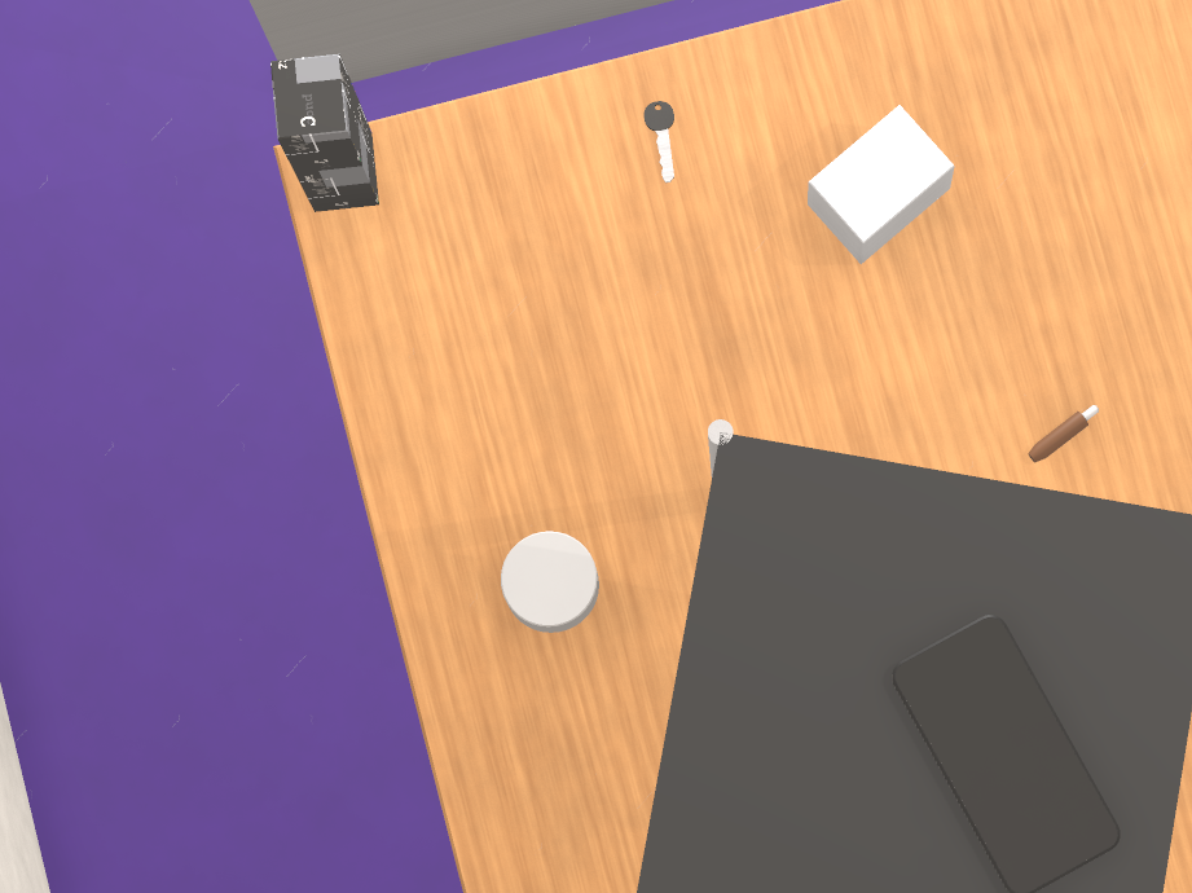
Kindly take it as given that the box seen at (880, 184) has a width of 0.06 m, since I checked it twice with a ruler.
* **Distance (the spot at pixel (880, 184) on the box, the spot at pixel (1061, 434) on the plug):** 0.2 m.
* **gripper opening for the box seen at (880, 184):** 0.06 m.
